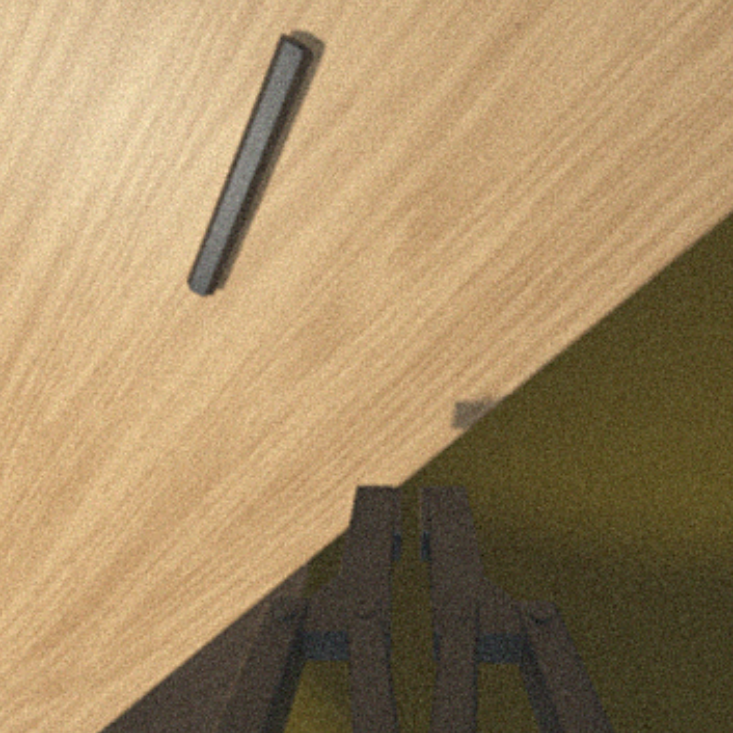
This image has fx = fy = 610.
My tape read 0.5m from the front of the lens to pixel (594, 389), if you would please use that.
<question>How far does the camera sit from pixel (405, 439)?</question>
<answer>0.136m.</answer>
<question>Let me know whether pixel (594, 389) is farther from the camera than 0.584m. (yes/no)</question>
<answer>No.</answer>
